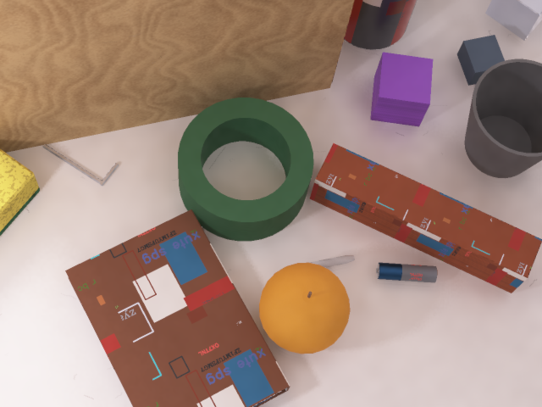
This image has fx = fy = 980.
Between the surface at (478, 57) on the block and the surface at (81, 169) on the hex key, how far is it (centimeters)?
I'd say 37.5 centimetres.
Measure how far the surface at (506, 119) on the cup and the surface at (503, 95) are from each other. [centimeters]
Roughly 3.3 centimetres.
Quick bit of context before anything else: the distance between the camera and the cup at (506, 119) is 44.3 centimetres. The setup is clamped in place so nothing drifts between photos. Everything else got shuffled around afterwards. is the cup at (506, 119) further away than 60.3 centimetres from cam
no
